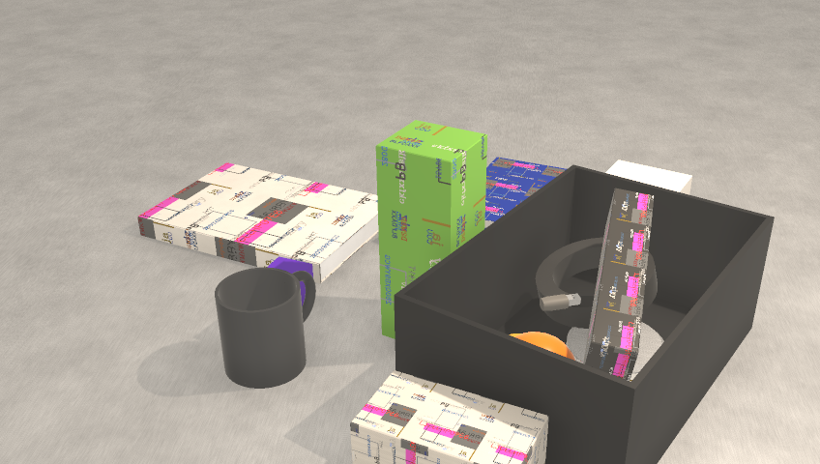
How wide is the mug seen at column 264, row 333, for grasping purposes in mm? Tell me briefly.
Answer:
About 71 millimeters.
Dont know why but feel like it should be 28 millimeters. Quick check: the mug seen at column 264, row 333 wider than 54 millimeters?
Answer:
Yes
